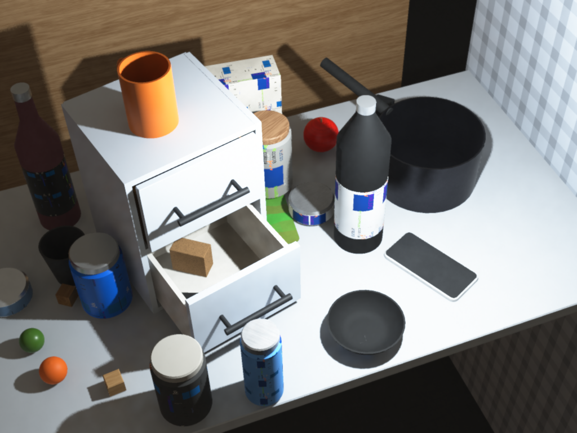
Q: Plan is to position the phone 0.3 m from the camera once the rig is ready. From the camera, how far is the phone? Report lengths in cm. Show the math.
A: True size ~ 15.4 cm
Edge pixels: (395, 242), (467, 289)
Size in pixels = sqrt((467 - 395)**2 + (289 - 242)**2) = 86 px
Focal length ~ 850 px
Depth = focal length * true size / size in pixels = 850 * 15.4 / 86 = 152.2 cm
